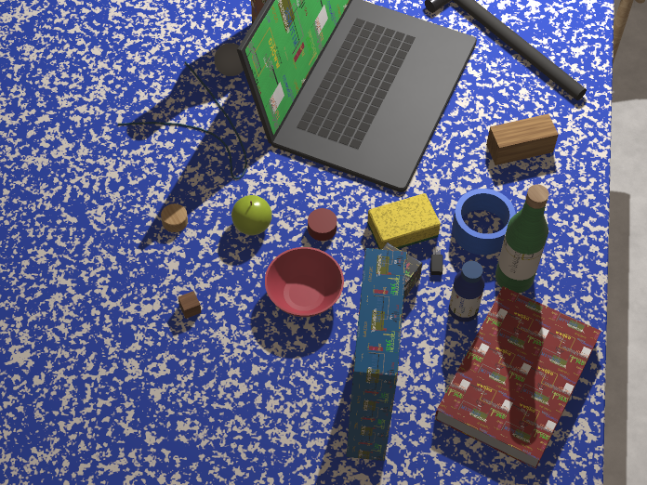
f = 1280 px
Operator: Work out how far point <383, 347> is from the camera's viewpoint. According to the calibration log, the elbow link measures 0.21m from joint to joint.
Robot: 1.63m
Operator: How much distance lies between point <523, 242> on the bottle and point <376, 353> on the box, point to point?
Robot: 0.36m
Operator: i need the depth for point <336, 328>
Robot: 1.95m
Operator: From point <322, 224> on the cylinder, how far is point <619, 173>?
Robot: 1.35m
